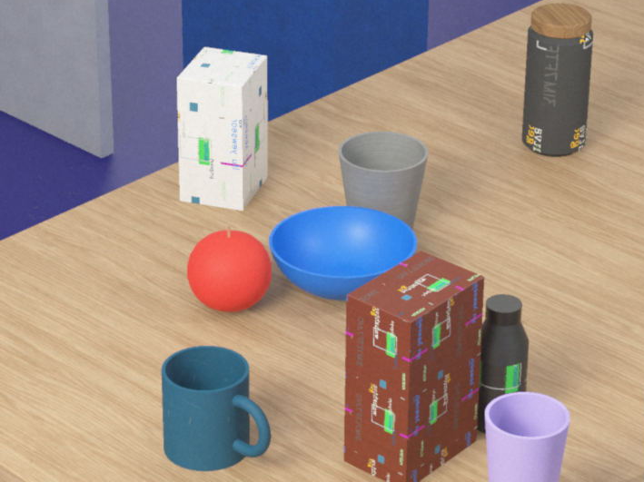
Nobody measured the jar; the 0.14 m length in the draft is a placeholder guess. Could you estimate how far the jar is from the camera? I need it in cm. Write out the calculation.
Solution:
True size ≈ 15.9 cm
Endpoints: (553, 156), (562, 3)
Apparent size = √((562 - 553)² + (156 - 3)²) = 153 px
Focal length ≈ 2260 px
Distance = focal length × true size / apparent size = 2260 × 15.9 / 153 = 234.9 cm
